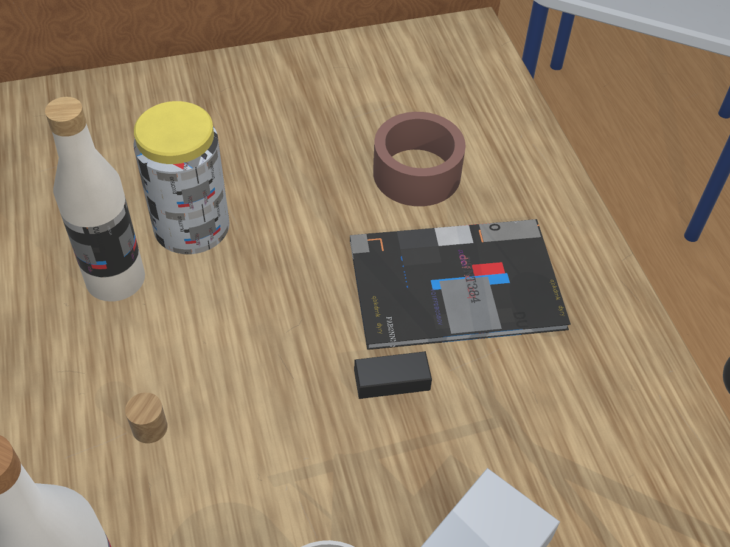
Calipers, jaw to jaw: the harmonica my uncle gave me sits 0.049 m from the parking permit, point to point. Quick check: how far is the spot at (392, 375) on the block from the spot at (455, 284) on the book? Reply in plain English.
The distance is about 0.135 m.
